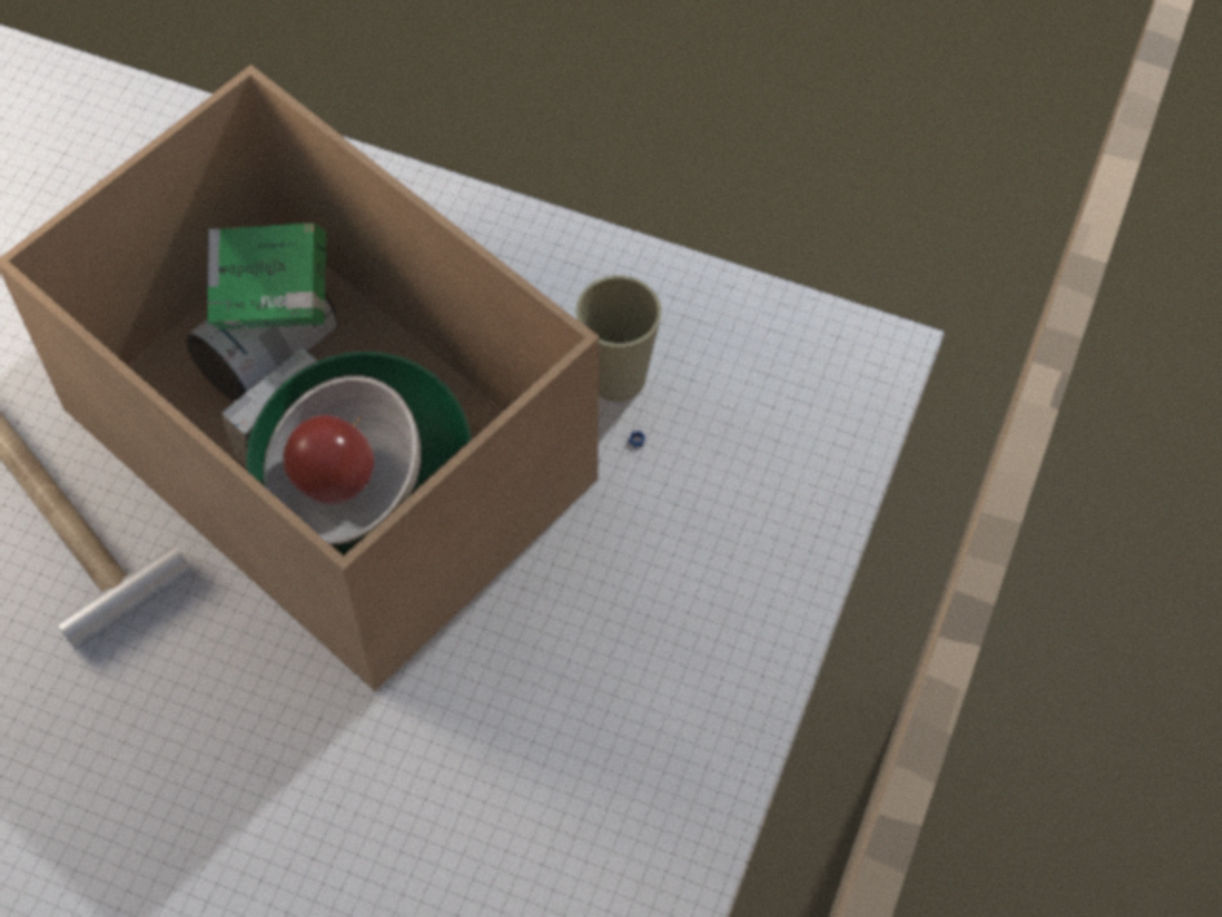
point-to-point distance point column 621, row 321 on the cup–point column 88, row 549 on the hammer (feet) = 1.6
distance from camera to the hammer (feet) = 5.2
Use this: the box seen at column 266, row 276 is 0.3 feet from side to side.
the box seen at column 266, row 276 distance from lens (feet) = 5
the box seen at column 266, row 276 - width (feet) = 0.3
